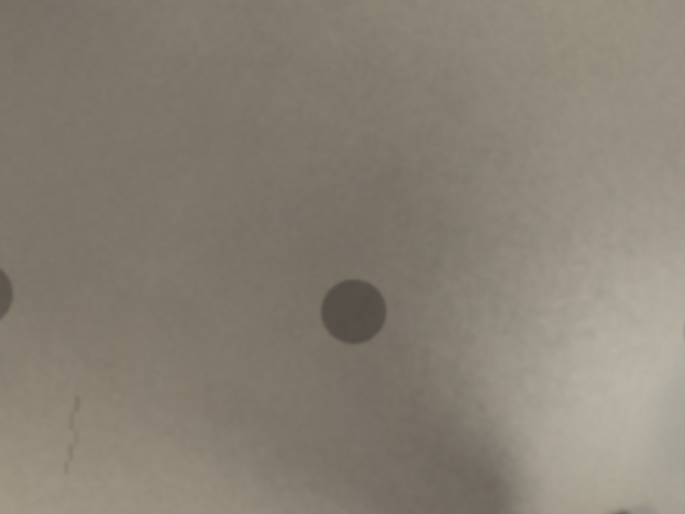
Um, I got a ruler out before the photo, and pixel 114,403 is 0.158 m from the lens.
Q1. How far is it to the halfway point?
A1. It works out to 0.079 m.

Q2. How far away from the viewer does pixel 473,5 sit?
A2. That's 0.151 m.

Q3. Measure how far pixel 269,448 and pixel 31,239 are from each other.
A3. 0.039 m

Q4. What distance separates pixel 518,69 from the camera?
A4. 0.152 m from the camera.

